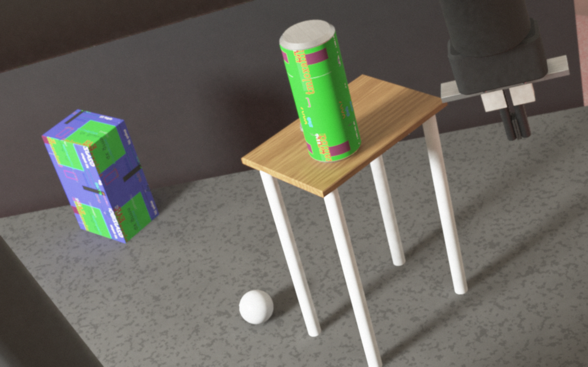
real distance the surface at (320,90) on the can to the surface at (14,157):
93.7 centimetres
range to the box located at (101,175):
143.4 centimetres
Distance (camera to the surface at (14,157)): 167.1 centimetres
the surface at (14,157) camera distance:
167.1 centimetres
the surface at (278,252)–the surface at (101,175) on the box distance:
23.5 centimetres
